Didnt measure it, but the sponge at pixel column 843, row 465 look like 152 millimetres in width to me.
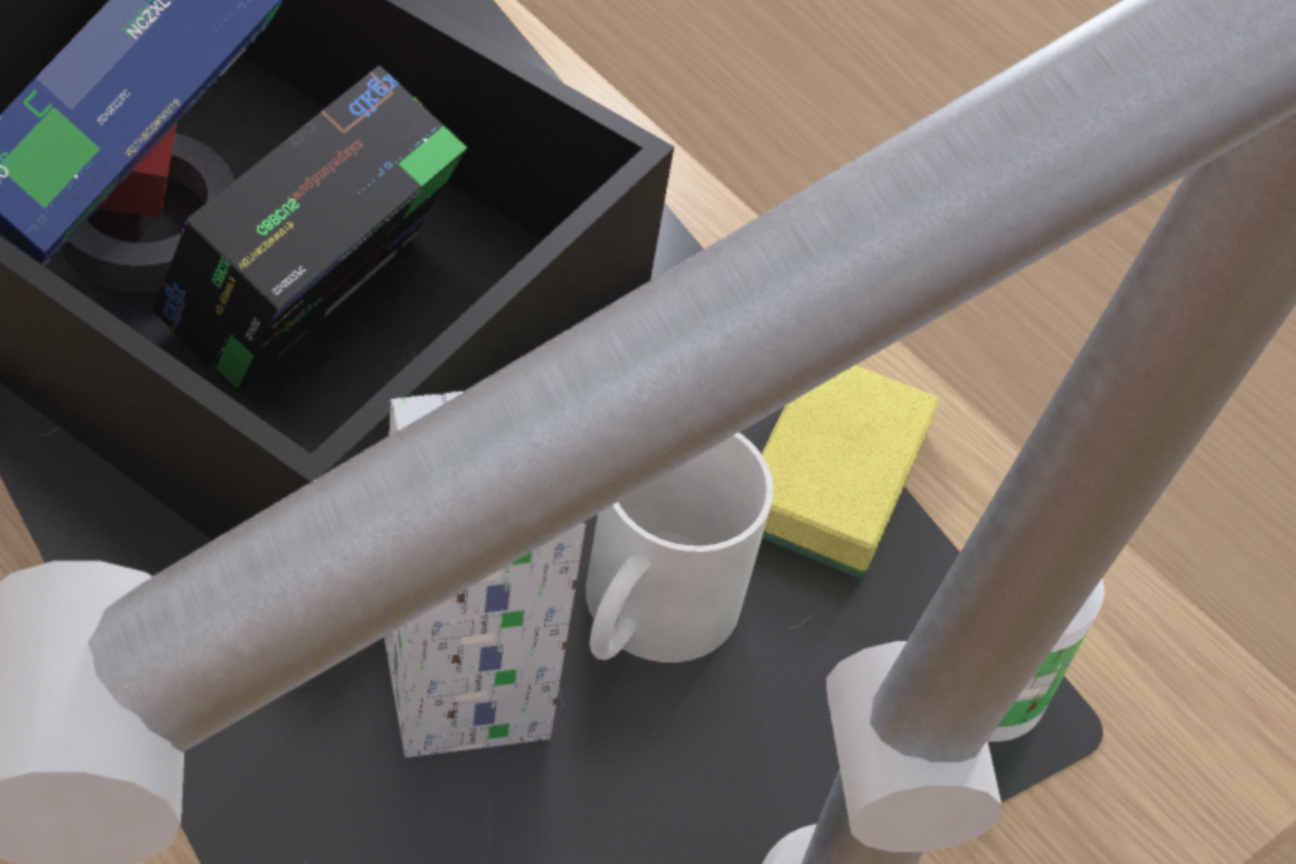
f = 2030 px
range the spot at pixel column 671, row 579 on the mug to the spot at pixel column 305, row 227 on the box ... 271 millimetres
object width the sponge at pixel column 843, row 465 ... 74 millimetres
